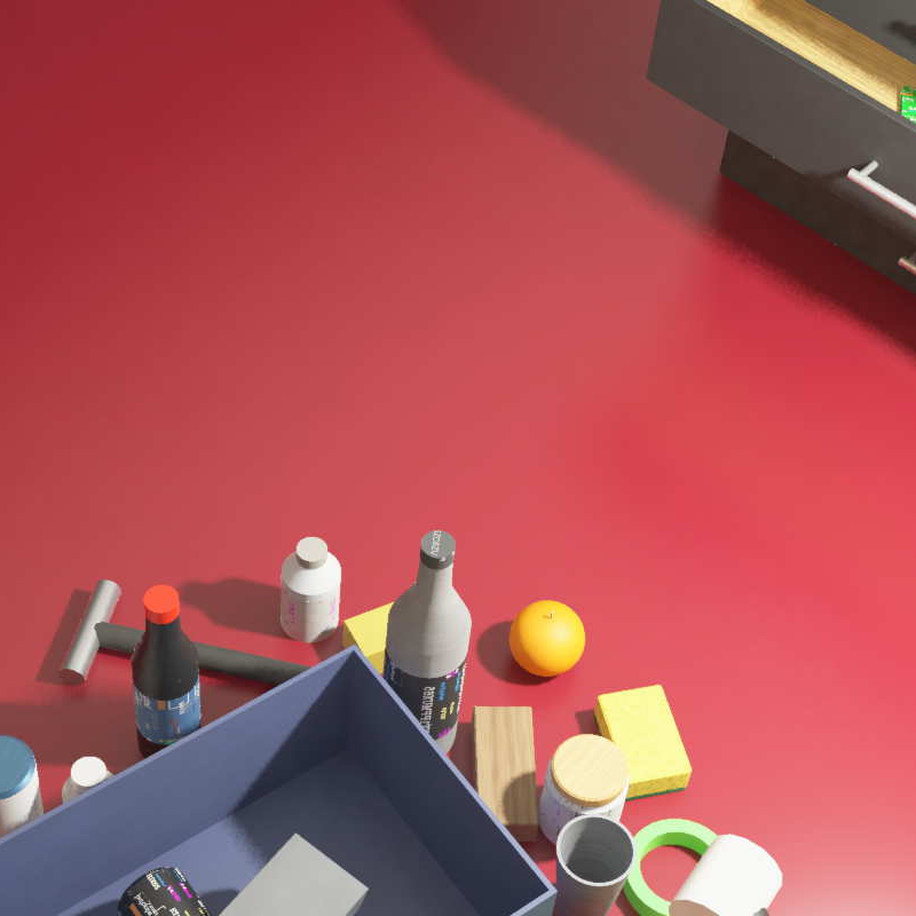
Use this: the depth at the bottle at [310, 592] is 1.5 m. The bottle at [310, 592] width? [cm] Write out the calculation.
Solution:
Depth ≈ 150.0 cm, as given
Opposite edges: (280, 588), (339, 591)
Apparent size = √((339 − 280)² + (591 − 588)²) = 59 px
Focal length ≈ 2000 px
Physical size = depth × apparent size / focal length = 150.0 × 59 / 2000 = 4.4 cm
